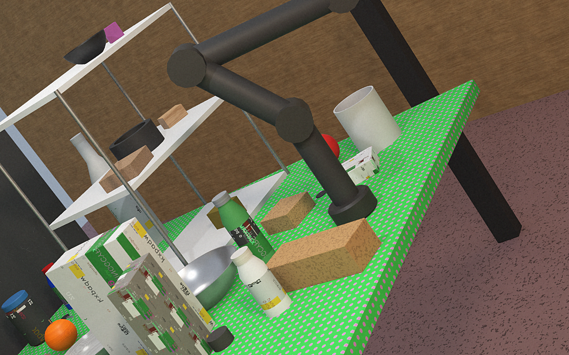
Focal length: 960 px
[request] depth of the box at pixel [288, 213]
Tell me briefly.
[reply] The box at pixel [288, 213] sits 5.5 ft from the camera.
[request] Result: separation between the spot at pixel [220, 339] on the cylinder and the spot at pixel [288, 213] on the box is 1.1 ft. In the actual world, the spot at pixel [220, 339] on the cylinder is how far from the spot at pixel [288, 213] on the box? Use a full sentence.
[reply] The distance from the spot at pixel [220, 339] on the cylinder to the spot at pixel [288, 213] on the box is 1.1 ft.
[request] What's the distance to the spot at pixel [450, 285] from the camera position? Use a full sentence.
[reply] The distance between the lens and the spot at pixel [450, 285] is 10.2 ft.
